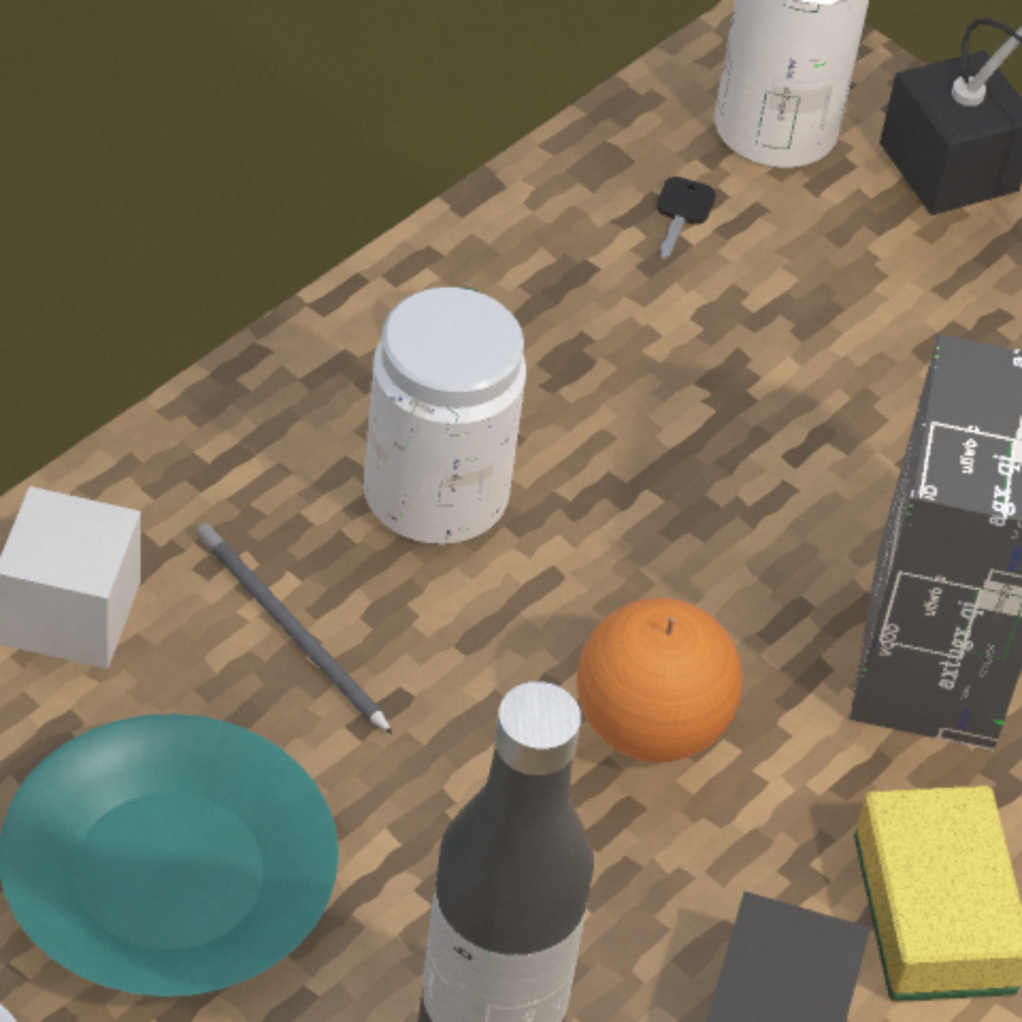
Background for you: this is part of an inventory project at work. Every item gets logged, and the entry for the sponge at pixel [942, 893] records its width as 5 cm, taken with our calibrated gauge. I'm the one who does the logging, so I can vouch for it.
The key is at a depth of 139 cm.
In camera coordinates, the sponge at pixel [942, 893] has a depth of 115 cm.
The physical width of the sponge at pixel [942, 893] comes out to 5 cm.
